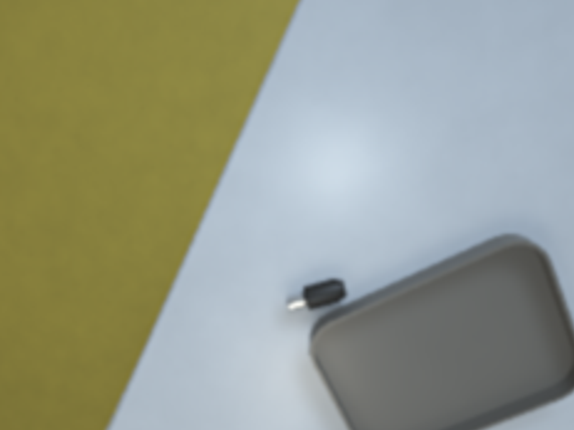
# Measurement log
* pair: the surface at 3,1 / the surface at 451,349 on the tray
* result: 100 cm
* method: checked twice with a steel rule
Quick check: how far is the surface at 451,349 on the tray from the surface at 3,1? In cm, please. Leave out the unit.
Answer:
100
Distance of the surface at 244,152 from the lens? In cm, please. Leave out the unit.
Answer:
35.4
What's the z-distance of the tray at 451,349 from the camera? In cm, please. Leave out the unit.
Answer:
38.1
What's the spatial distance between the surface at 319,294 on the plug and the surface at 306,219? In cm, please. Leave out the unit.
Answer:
4.6
